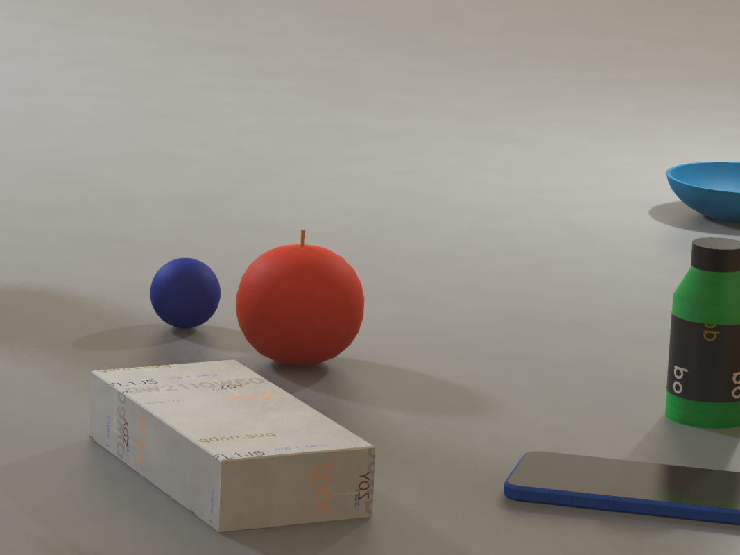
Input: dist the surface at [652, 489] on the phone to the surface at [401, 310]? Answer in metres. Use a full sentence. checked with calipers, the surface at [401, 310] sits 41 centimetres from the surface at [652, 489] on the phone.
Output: The Euclidean distance from the surface at [652, 489] on the phone to the surface at [401, 310] measures 0.41 metres.
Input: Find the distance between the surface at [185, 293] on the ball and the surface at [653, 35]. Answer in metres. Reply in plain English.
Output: Straight-line distance, the surface at [185, 293] on the ball to the surface at [653, 35]: 1.26 metres.
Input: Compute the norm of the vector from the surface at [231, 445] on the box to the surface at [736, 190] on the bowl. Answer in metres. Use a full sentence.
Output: A string stretched from the surface at [231, 445] on the box to the surface at [736, 190] on the bowl would measure 0.87 metres.
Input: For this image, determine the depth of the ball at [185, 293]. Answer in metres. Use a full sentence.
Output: The z-distance from the camera to the ball at [185, 293] is 2.06 metres.
